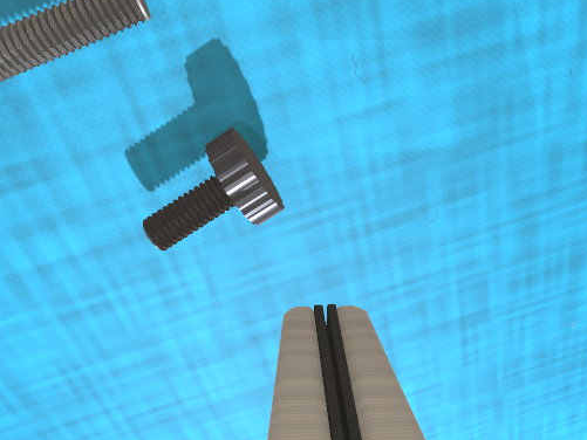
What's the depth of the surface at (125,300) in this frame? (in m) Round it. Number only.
0.16

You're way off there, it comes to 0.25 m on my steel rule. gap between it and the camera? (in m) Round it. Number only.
0.25

